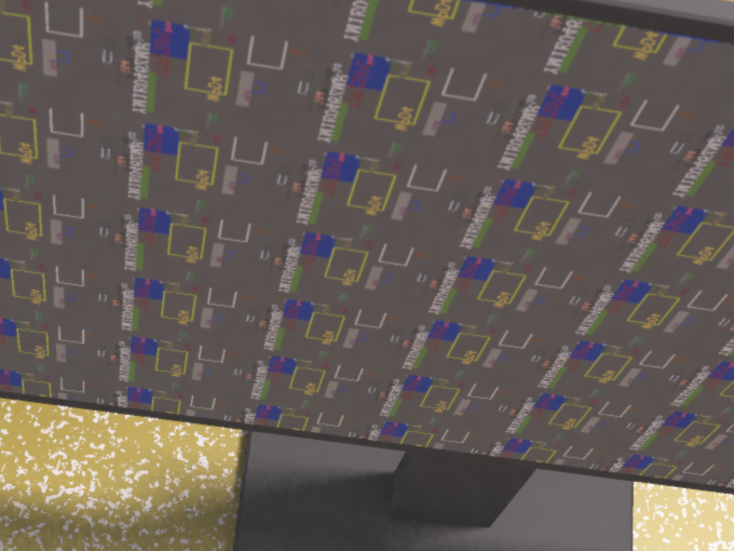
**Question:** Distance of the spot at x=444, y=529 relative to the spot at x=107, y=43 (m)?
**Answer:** About 0.477 meters

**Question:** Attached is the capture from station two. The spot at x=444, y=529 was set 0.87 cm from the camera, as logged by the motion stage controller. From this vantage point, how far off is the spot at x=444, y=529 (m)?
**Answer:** Roughly 0.868 meters. The 0.87 cm figure must have the wrong number or unit.

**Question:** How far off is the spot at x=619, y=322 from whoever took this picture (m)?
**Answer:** About 0.594 meters

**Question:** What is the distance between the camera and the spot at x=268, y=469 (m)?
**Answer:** About 0.867 meters

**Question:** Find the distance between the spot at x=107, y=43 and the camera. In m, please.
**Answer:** About 0.453 meters

